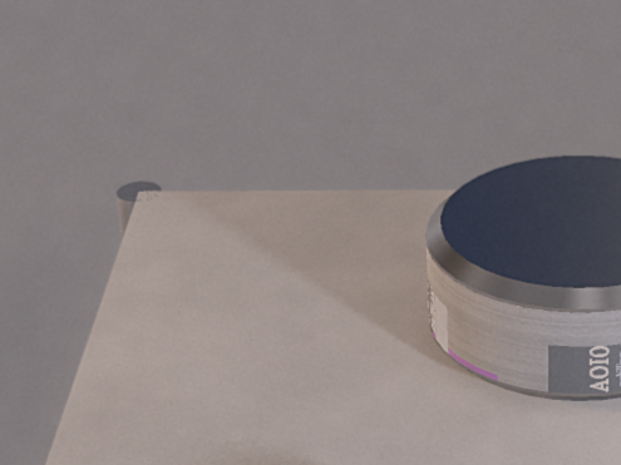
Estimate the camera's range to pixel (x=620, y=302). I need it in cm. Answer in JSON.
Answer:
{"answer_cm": 54.7}
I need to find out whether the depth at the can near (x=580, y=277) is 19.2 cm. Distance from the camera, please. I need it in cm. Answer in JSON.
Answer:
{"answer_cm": 55.3}
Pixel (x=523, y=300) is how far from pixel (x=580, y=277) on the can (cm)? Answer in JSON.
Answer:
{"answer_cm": 1.6}
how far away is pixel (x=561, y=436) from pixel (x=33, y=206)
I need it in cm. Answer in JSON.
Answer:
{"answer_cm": 352.5}
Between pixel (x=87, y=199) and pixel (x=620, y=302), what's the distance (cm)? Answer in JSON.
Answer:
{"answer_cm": 352.6}
